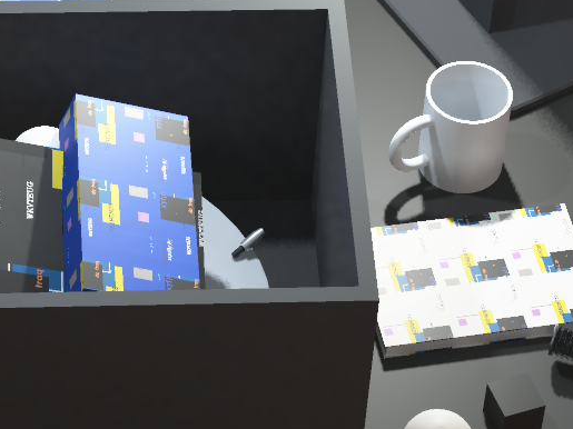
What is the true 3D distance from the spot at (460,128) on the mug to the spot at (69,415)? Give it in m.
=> 0.43
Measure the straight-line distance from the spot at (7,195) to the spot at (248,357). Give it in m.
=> 0.22
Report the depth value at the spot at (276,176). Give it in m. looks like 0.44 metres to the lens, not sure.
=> 2.5
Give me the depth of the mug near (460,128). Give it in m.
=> 2.49
